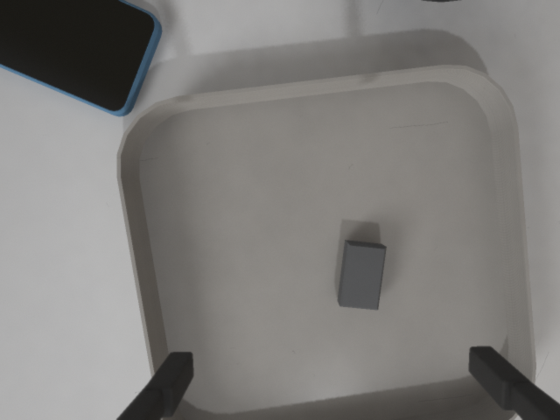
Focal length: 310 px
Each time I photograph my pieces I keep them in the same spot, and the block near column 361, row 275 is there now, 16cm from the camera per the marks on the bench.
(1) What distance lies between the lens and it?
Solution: 16cm
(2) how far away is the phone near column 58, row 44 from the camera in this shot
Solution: About 16.4cm
